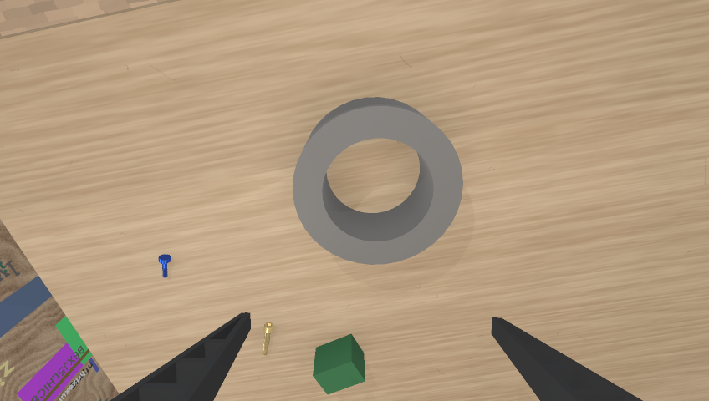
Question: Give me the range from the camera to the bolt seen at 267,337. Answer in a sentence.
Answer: Relative to the camera, the bolt seen at 267,337 sits at a depth of 33.2 cm.

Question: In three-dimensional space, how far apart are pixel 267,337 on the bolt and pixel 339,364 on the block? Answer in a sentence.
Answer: A straight line from pixel 267,337 on the bolt to pixel 339,364 on the block would be 7.6 cm long.

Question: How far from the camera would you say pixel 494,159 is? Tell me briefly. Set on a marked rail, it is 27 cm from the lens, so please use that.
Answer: Pixel 494,159 sits 27 cm from the camera.

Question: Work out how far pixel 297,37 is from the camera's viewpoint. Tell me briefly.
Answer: Pixel 297,37 is at a depth of 23.2 cm.

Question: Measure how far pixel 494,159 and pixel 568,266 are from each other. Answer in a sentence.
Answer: The direct distance between pixel 494,159 and pixel 568,266 works out to 13.4 cm.

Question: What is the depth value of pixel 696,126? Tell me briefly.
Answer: Along the camera's viewing axis, pixel 696,126 is 26.2 cm out.

